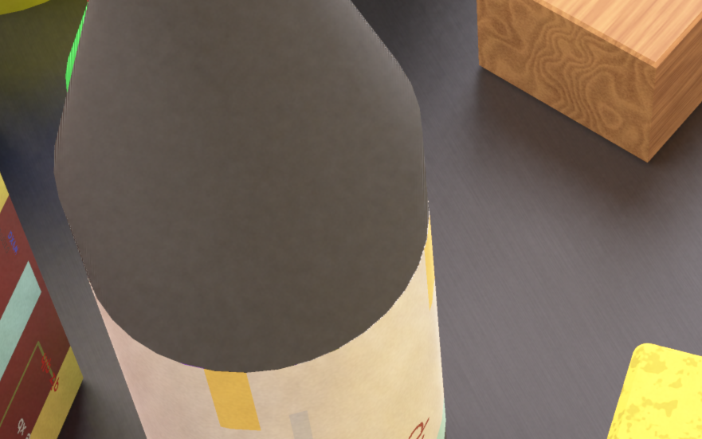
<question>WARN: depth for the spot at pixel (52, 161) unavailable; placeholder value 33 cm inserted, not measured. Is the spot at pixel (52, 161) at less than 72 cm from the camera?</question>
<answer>yep</answer>
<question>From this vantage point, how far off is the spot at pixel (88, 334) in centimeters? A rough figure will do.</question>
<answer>The z-distance from the camera to the spot at pixel (88, 334) is 44 cm.</answer>
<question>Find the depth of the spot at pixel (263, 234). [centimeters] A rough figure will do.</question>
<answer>The depth of the spot at pixel (263, 234) is 28 cm.</answer>
